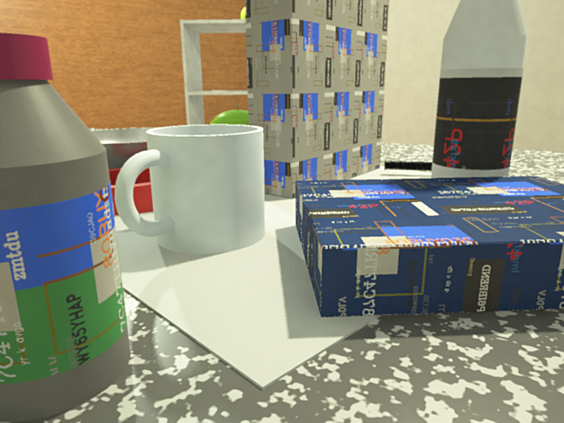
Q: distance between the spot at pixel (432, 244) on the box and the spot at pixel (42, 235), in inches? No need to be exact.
approximately 6 inches

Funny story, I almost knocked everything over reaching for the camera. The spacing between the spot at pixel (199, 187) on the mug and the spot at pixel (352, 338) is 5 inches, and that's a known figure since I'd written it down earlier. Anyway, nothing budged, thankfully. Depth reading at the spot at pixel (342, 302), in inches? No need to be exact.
approximately 8 inches

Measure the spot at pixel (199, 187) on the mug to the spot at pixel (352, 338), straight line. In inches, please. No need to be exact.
5 inches

